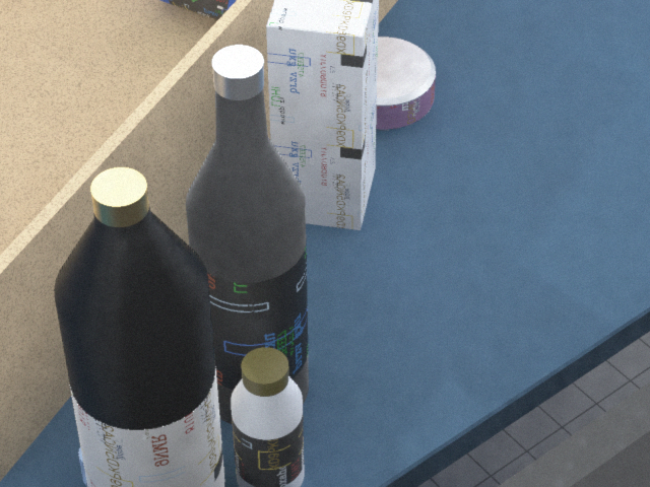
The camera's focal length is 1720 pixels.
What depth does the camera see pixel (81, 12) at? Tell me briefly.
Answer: It's about 59.6 inches away.
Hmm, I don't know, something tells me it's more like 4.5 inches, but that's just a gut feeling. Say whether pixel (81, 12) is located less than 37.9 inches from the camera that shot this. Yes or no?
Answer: No.
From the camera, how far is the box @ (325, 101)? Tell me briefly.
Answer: 48.8 inches.
